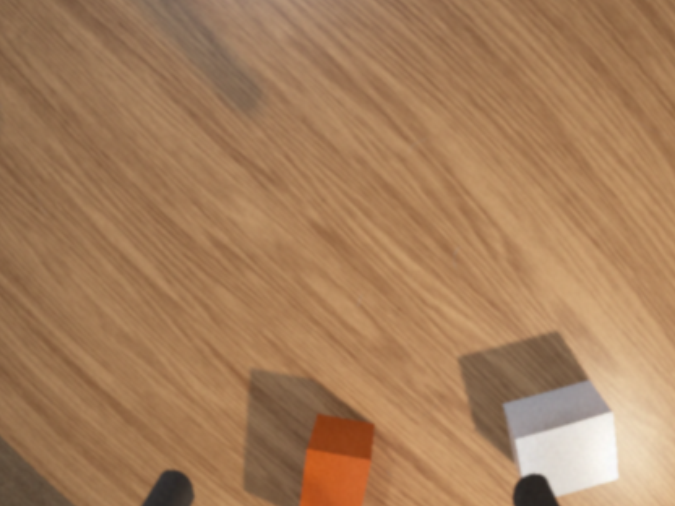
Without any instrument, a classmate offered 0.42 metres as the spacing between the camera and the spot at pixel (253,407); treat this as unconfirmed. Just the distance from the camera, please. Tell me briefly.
0.3 metres.
